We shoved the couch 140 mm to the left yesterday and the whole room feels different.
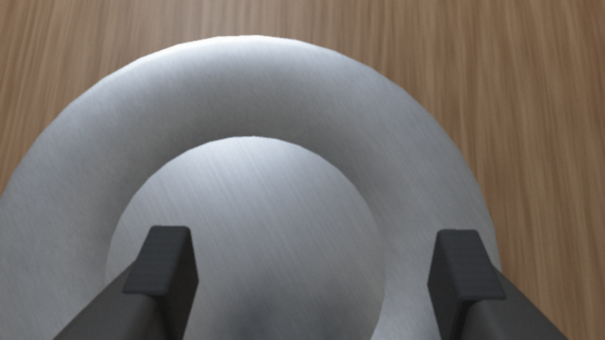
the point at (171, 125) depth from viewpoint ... 202 mm
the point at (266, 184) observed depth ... 201 mm
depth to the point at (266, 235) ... 195 mm
